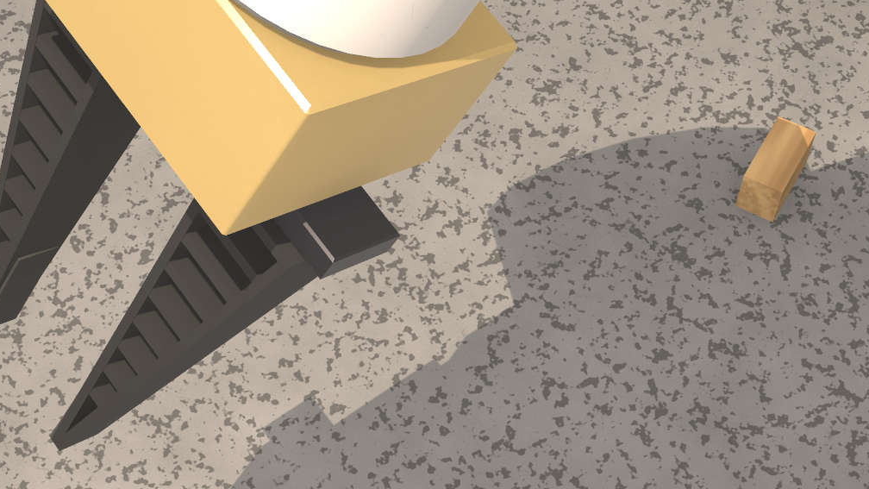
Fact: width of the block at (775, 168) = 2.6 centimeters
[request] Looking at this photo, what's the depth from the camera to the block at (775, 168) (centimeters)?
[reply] 103.5
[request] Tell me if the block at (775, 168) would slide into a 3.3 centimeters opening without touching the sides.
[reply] yes
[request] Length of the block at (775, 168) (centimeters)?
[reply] 5.7
